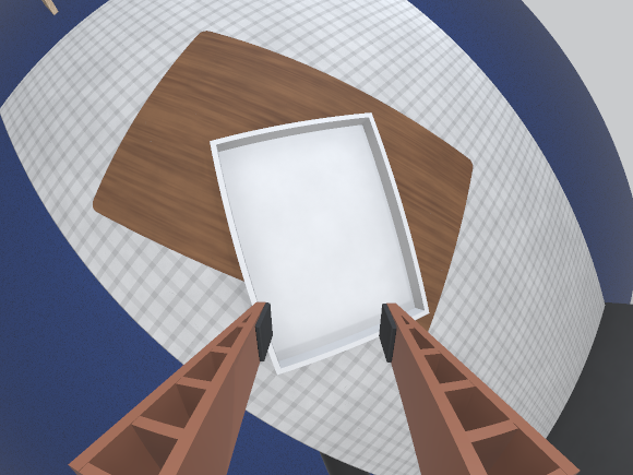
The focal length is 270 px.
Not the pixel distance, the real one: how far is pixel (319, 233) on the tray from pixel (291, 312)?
Around 4 inches
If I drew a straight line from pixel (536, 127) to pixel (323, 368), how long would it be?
Around 91.2 inches
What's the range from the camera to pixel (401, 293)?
Around 13.7 inches
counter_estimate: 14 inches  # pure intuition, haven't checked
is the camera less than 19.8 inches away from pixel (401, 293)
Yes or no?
Yes
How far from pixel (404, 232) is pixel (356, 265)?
Around 2.9 inches
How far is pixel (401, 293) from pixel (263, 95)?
Around 12.7 inches
